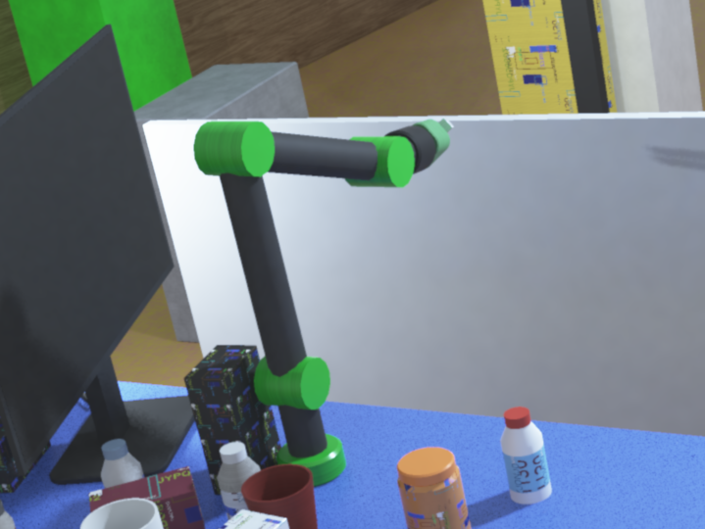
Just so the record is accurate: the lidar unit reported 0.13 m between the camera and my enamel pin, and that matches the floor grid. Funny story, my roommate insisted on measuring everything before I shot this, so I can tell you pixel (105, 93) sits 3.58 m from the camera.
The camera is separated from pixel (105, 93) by 3.58 m.
